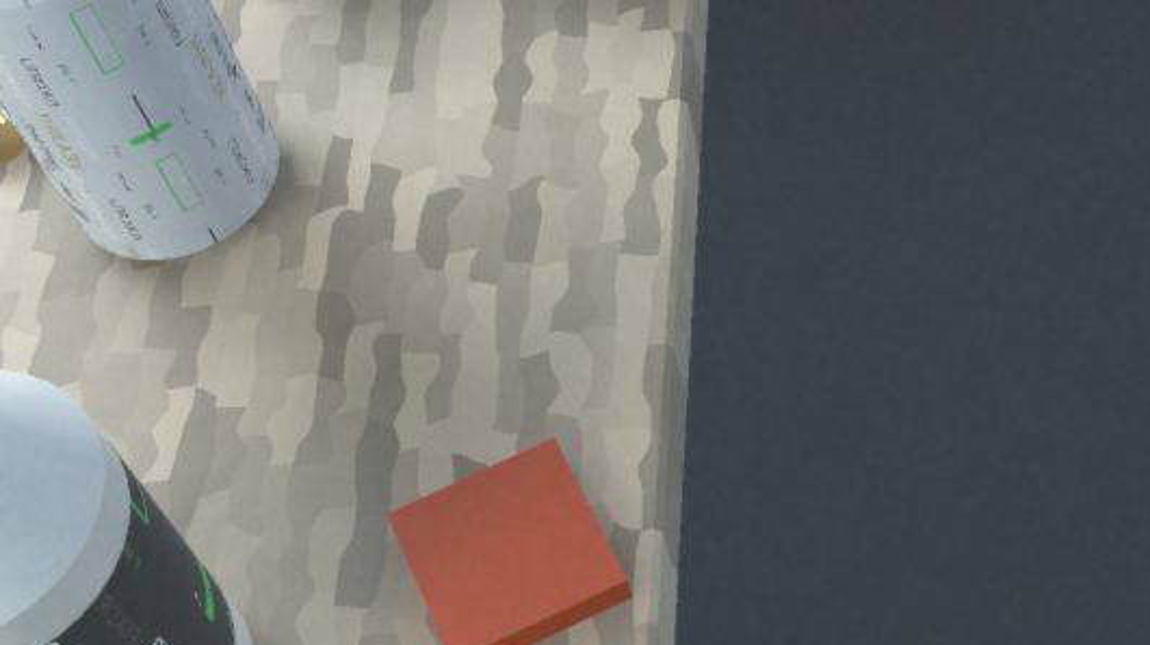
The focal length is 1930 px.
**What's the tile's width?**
4.6 cm

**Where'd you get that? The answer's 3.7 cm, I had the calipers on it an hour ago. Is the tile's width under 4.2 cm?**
yes

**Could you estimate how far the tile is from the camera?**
38 cm

